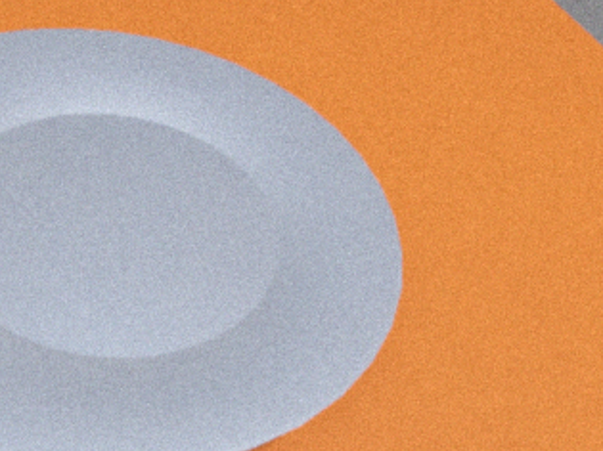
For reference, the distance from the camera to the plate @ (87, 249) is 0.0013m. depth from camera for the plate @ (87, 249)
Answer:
It looks closer to 0.332m, so I'd double-check that 0.0013m.
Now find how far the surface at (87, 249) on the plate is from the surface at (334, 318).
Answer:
0.112m
